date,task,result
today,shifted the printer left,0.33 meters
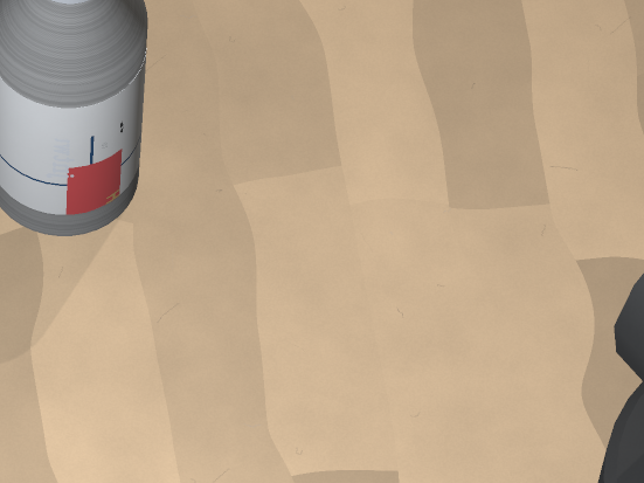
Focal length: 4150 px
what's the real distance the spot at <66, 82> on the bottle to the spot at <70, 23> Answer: about 0.02 meters
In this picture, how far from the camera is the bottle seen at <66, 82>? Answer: about 1.46 meters
